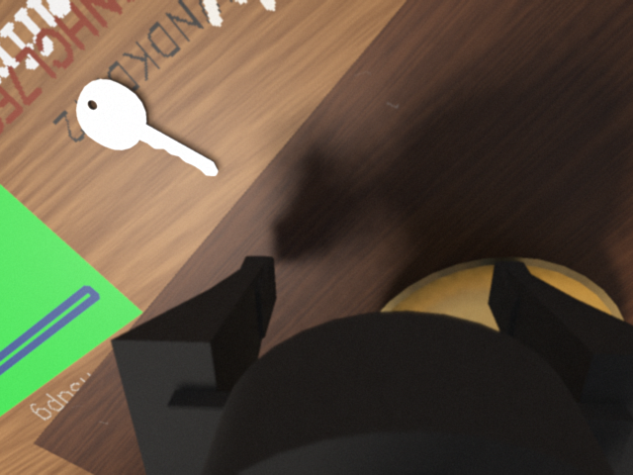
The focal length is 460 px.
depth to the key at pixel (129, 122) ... 176 mm.
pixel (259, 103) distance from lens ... 173 mm.
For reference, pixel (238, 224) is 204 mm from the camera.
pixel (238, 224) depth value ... 204 mm.
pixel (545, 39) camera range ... 165 mm.
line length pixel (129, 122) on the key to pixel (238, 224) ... 59 mm.
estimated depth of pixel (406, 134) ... 183 mm.
